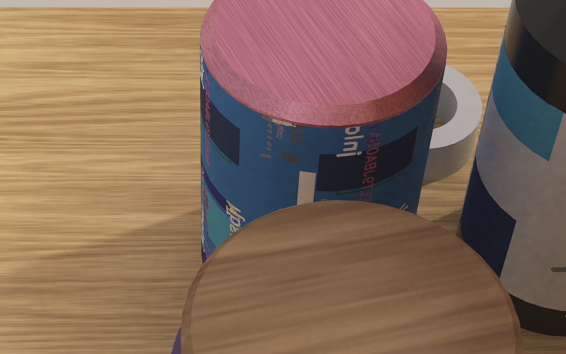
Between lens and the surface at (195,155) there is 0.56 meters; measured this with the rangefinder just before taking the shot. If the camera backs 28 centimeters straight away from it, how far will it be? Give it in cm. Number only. 84
